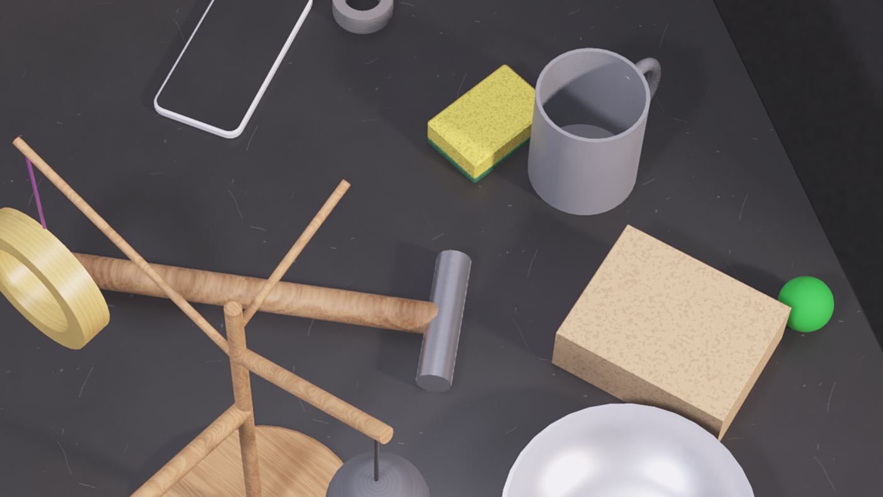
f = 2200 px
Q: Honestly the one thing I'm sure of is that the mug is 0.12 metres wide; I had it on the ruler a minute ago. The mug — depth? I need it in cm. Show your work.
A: Actual size ≈ 12.0 cm (your figure)
Edge pixels: (532, 122), (642, 141)
Apparent size = sqrt((642 - 532)^2 + (141 - 122)^2) = 112 px
Distance from the camera = focal length * actual size / apparent size = 2200 * 12.0 / 112 = 235.7 cm
